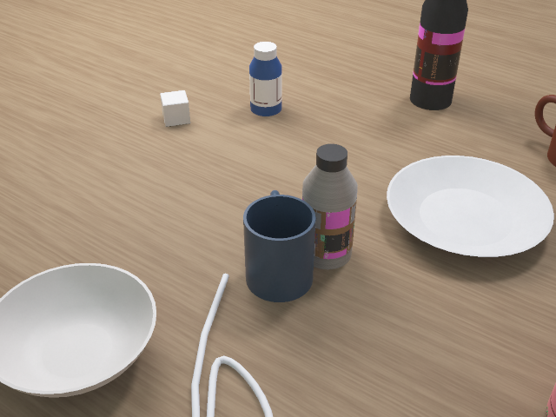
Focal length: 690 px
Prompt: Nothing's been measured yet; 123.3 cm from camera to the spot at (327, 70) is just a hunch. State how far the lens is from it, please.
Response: Somewhere near 106.5 cm.

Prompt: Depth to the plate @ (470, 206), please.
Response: Around 79.6 cm.

